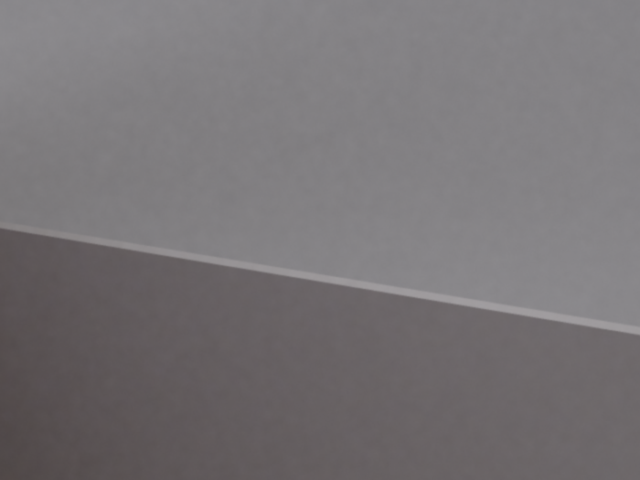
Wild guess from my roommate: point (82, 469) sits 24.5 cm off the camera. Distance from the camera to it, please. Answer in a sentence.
The range from the camera to point (82, 469) is 27.6 cm.
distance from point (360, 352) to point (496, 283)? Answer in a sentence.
The segment joining point (360, 352) and point (496, 283) has a length of 2.4 cm.
